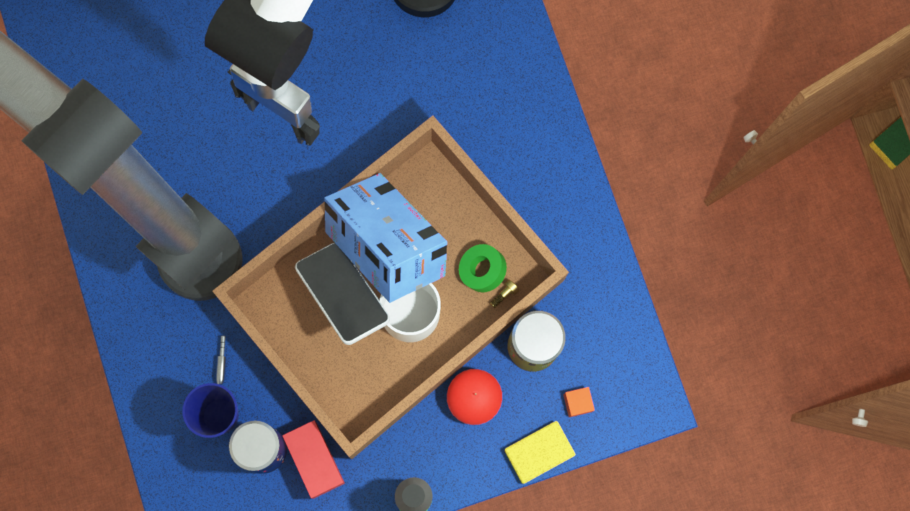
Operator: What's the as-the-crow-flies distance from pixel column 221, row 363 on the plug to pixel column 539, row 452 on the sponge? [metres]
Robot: 0.47
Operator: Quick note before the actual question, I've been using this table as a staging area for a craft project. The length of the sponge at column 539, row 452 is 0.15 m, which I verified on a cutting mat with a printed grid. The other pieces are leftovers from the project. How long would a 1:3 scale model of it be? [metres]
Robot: 0.05
